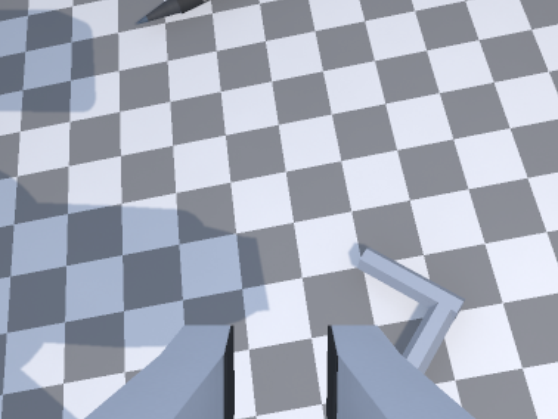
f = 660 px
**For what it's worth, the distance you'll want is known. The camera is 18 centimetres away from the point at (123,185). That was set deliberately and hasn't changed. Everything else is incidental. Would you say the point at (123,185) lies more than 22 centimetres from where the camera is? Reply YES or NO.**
NO

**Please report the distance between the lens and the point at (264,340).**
15.6 centimetres

